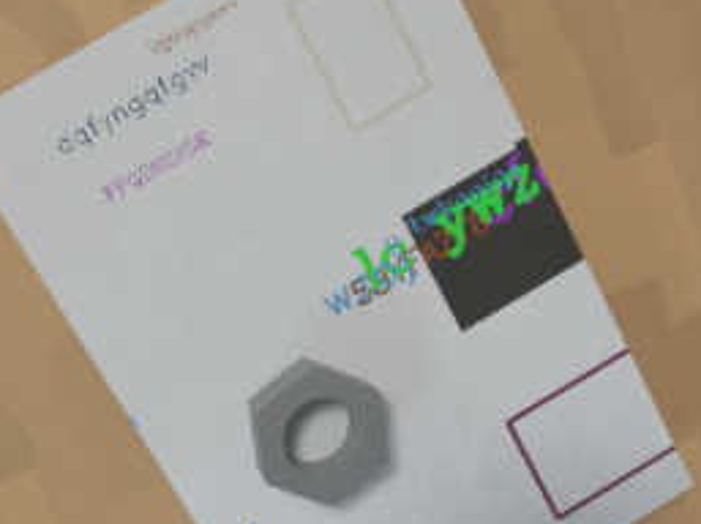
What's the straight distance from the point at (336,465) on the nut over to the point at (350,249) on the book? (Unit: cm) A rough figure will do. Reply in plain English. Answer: About 6 cm.
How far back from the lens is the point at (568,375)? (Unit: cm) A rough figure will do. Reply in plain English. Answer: Around 29 cm.
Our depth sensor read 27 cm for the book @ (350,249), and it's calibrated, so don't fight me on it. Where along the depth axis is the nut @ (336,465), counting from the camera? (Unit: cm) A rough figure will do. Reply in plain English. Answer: It's 26 cm away.
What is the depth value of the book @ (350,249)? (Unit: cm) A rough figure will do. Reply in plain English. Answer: According to the information above, 27 cm.
